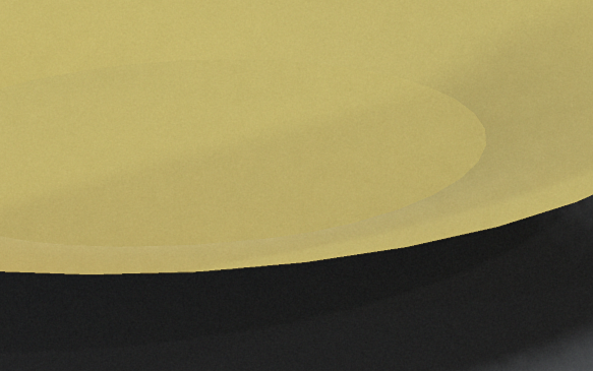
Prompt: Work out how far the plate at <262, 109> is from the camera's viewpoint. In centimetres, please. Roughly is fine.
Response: 71 centimetres

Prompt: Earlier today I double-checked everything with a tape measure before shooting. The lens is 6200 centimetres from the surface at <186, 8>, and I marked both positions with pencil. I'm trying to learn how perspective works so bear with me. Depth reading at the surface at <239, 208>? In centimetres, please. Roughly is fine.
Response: 65 centimetres

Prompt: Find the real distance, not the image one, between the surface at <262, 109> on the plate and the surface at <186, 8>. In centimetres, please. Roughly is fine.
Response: 6 centimetres

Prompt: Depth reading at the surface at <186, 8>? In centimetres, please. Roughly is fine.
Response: It looks closer to 76 centimetres, so I'd double-check that 6200 centimetres.

